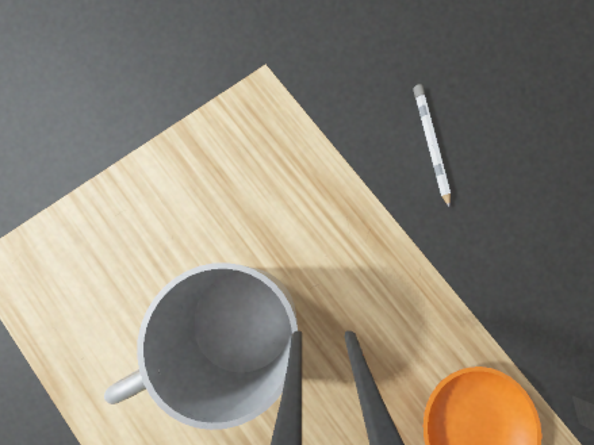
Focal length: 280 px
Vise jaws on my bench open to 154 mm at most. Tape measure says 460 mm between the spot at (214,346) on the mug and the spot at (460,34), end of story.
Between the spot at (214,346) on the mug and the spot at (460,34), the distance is 460 mm.
